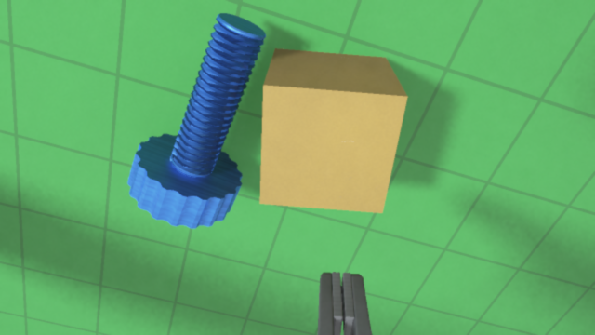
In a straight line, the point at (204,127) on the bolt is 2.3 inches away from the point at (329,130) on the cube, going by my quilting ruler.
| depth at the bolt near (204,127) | 7.2 inches. |
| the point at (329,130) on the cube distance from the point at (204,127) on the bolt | 2.3 inches. |
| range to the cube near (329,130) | 6.4 inches. |
